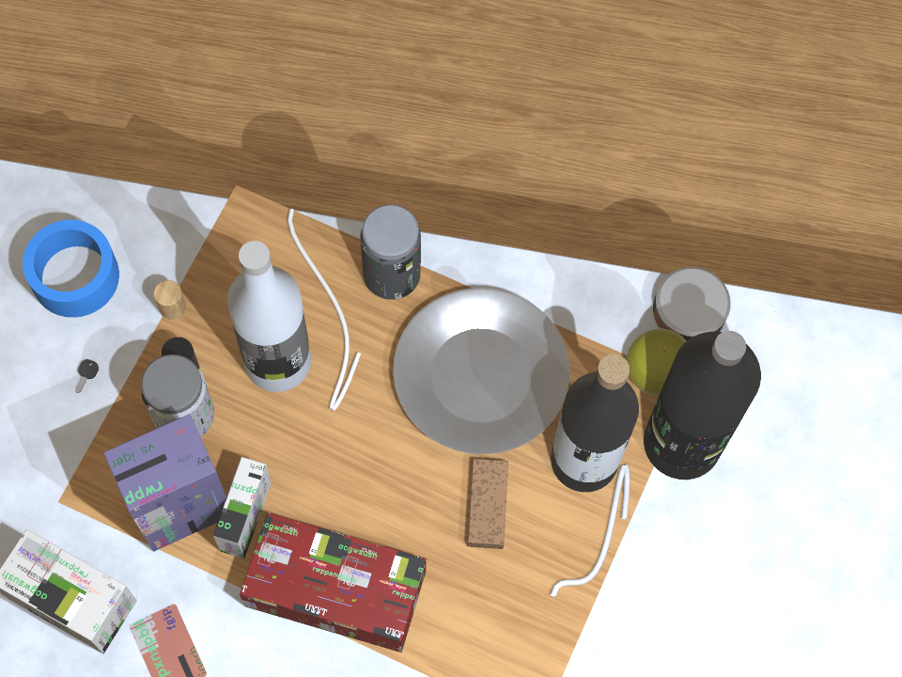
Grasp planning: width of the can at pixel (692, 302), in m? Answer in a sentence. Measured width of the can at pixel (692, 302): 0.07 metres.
The width of the can at pixel (692, 302) is 0.07 metres.
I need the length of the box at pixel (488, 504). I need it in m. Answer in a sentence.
The overall length of the box at pixel (488, 504) works out to 0.08 metres.
